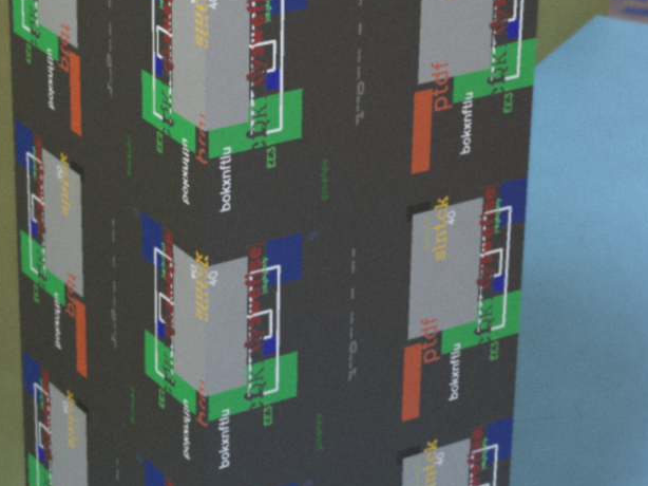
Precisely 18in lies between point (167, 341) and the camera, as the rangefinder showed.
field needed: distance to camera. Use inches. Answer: 18in
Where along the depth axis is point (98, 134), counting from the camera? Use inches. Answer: 18.2in
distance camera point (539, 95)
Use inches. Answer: 34.7in
